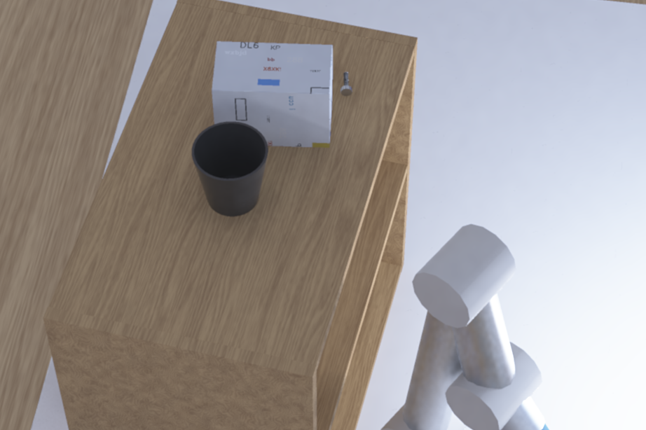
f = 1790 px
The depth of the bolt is 2.21 meters.
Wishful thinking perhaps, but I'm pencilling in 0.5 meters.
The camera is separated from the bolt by 2.21 meters.
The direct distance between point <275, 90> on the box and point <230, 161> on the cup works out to 0.1 meters.
